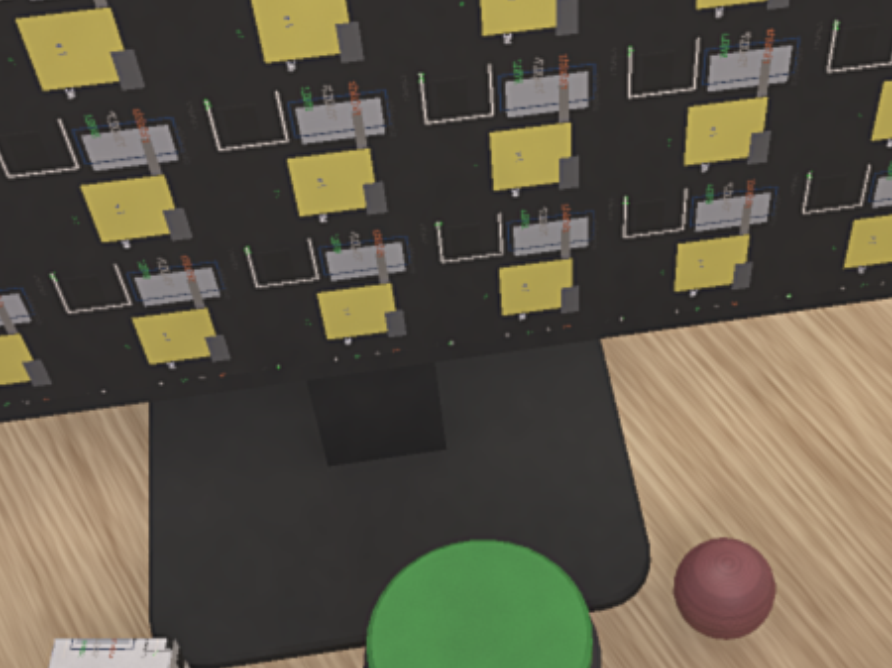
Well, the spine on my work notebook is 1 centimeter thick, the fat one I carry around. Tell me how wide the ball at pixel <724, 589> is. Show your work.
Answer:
Distance from the camera ≈ 60.0 cm
Edge pixels: (674, 588), (774, 588)
Apparent span = 774 - 674 = 100 px
Focal length ≈ 1460 px
Physical span = distance from the camera · apparent span / focal length = 60.0 · 100 / 1460 = 4.1 cm
